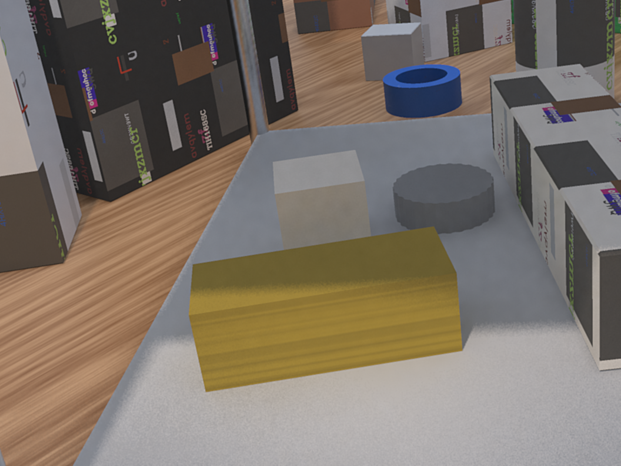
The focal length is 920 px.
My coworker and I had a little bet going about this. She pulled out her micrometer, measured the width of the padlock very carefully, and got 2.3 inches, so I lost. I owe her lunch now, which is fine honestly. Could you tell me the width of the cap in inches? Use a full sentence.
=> The physical width of the cap comes out to 1.6 inches.
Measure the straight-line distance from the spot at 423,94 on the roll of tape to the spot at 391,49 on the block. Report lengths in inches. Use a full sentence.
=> The segment joining the spot at 423,94 on the roll of tape and the spot at 391,49 on the block has a length of 3.4 inches.
